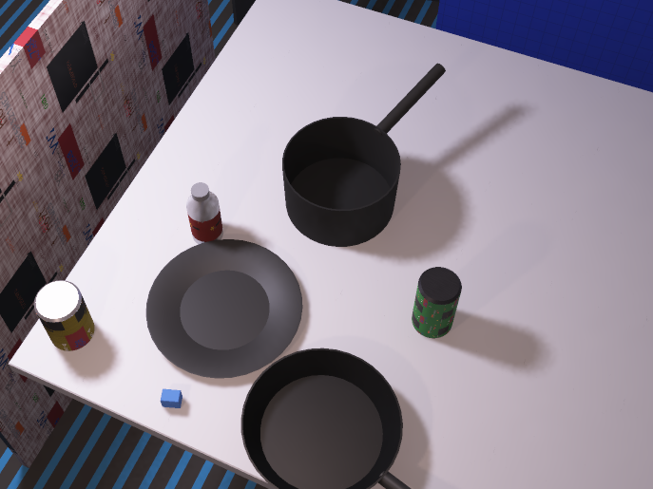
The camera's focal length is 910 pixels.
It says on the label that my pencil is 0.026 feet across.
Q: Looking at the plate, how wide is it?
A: 0.8 feet
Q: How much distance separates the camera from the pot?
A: 5.4 feet
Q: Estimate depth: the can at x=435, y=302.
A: 4.5 feet
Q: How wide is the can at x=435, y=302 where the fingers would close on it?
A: 0.2 feet
